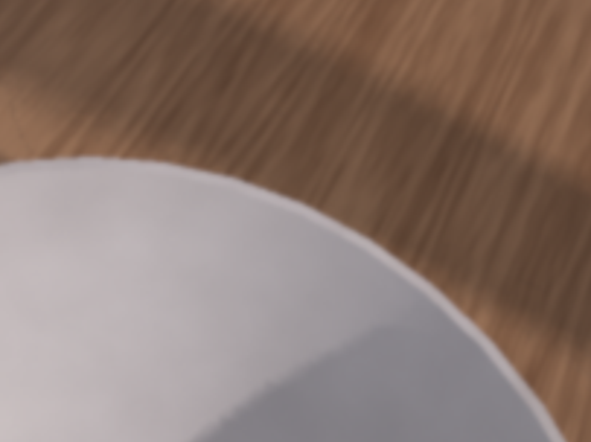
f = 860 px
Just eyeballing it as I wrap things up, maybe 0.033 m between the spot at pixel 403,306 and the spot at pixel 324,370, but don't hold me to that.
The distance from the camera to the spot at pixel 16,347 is 0.213 m.
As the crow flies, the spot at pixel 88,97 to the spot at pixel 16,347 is 0.115 m.
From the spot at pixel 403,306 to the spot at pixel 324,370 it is 0.028 m.
